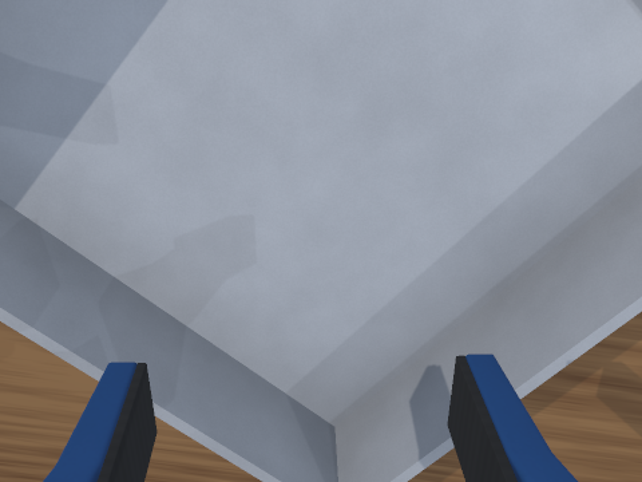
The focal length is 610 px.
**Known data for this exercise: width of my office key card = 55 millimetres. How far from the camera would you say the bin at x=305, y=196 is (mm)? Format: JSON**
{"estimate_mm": 245}

